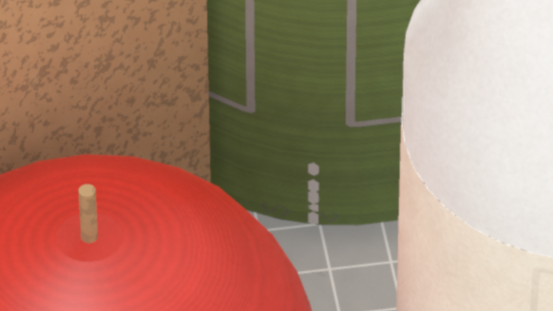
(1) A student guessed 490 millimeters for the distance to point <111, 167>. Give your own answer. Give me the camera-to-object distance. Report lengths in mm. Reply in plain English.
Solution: In camera coordinates, point <111, 167> has a depth of 648 millimeters.
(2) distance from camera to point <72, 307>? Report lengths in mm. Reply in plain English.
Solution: In camera coordinates, point <72, 307> has a depth of 626 millimeters.
